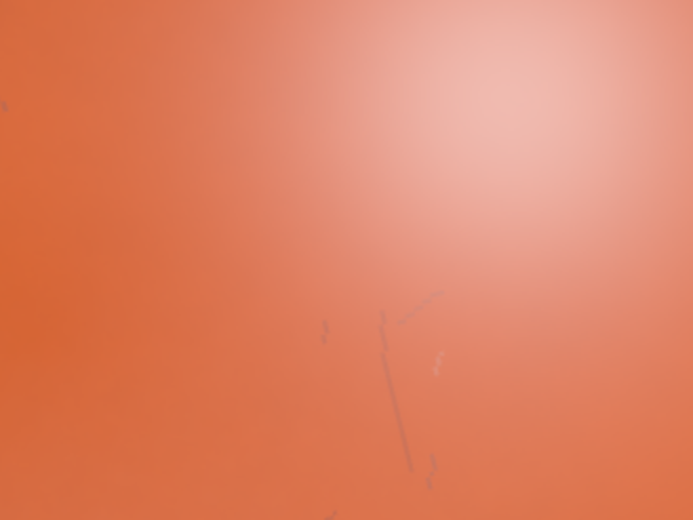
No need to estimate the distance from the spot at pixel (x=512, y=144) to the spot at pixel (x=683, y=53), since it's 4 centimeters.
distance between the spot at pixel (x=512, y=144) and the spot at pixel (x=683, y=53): 4 centimeters
